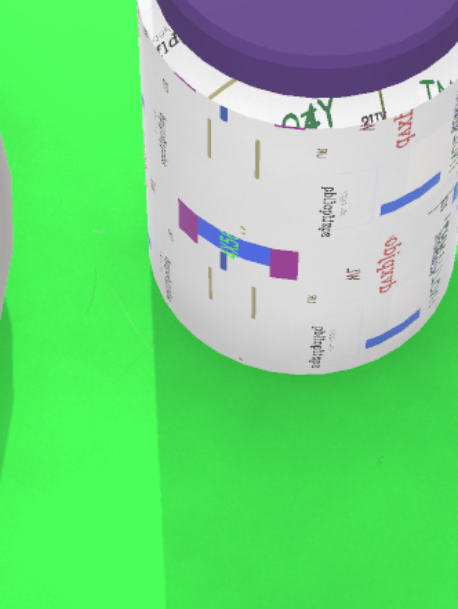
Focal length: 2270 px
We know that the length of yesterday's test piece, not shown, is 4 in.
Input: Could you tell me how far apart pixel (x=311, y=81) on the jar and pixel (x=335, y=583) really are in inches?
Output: 5.8 in.
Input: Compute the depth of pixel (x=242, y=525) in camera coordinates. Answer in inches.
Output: 23.2 in.
